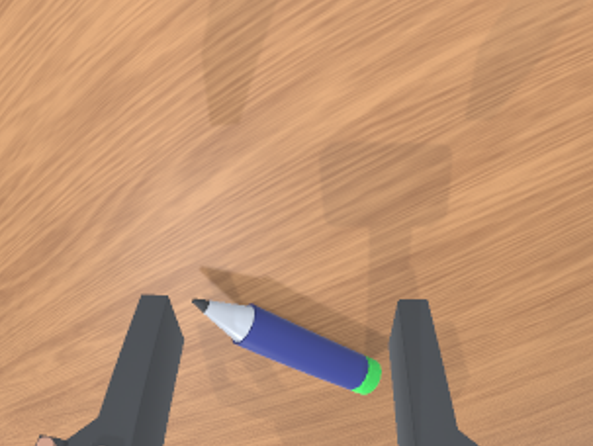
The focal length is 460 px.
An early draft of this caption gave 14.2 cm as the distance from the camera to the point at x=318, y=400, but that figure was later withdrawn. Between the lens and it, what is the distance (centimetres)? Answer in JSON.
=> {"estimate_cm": 26}
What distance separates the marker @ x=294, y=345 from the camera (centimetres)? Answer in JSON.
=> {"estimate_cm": 19.4}
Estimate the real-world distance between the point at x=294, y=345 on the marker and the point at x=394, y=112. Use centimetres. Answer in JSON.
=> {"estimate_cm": 10.8}
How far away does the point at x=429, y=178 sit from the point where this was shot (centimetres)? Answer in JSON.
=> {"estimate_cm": 15.4}
